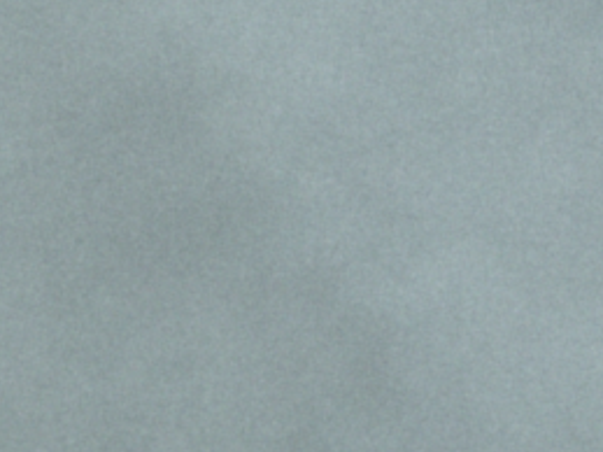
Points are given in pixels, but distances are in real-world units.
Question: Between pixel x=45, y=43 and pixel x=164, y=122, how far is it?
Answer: Measured in 3D, the distance from pixel x=164, y=122 to pixel x=45, y=43 is 2.9 cm.

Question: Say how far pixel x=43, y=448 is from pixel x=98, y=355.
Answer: The 3D distance between pixel x=43, y=448 and pixel x=98, y=355 comes to 2 cm.

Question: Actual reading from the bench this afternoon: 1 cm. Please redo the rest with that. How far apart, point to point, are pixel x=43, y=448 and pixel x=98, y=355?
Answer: Between pixel x=43, y=448 and pixel x=98, y=355, the distance is 1 cm.

